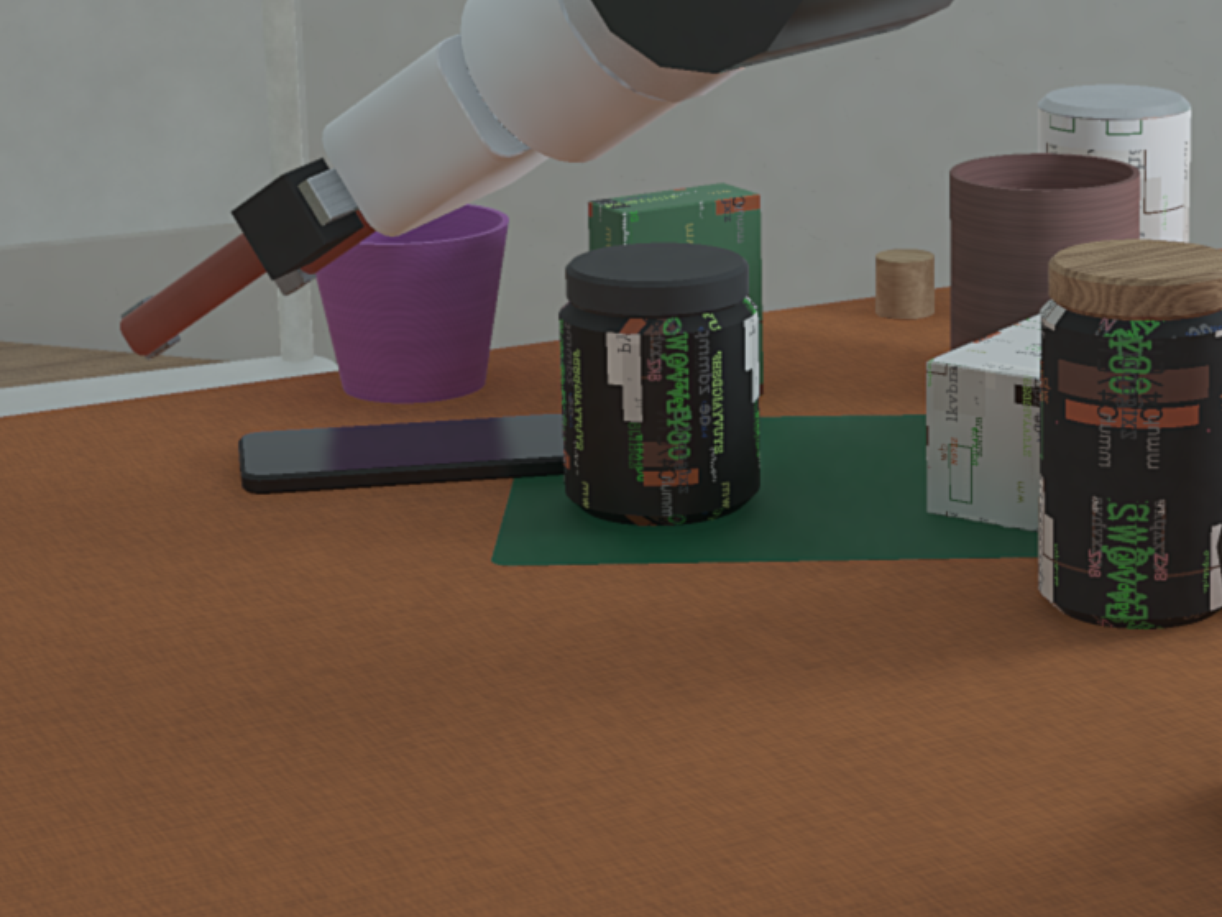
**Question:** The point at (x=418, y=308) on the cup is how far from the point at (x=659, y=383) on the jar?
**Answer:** 0.22 meters

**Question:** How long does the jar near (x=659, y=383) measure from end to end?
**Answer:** 0.11 meters

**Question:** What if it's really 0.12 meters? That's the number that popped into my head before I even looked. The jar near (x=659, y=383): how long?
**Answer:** 0.11 meters

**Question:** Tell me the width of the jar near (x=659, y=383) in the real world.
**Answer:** 0.08 meters

